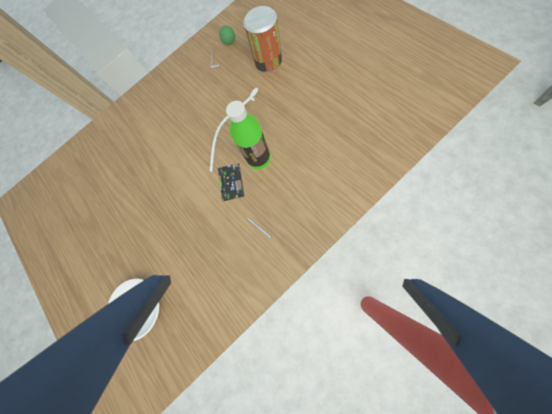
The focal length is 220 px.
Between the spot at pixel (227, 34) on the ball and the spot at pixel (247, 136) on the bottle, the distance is 392 mm.
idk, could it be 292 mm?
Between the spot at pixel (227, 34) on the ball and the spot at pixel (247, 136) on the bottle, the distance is 392 mm.
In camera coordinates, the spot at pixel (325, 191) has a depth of 469 mm.
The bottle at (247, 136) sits 383 mm from the camera.
